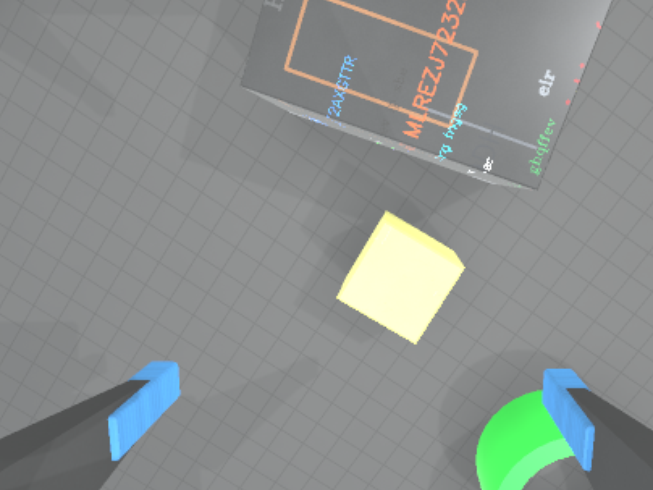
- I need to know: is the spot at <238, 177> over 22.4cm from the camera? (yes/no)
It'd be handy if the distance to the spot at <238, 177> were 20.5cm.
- yes
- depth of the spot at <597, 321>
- 24.4cm
